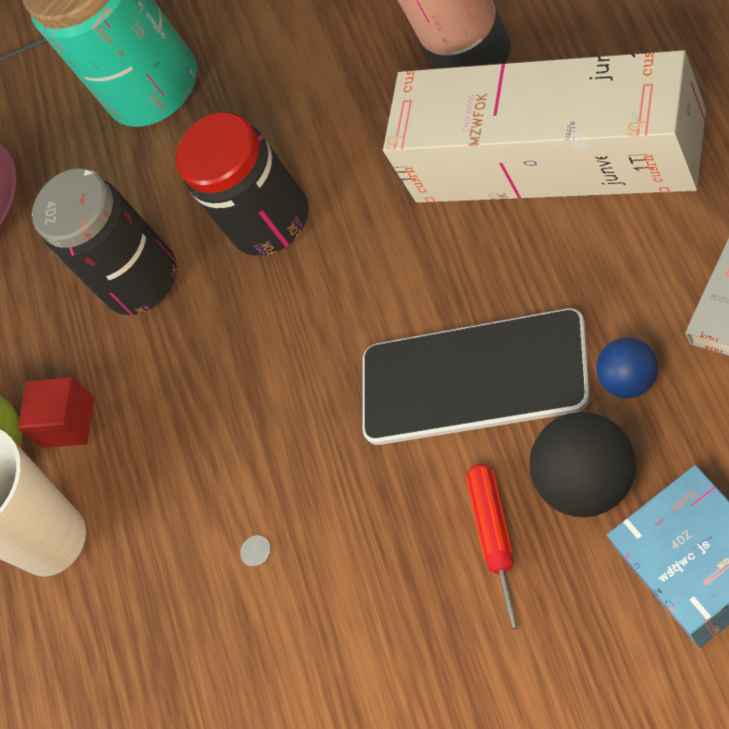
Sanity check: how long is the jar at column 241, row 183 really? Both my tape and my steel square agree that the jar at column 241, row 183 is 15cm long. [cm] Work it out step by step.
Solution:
Physical size = 15.0 cm (from the question)
There's nothing to calculate: the length is 15.0 cm.
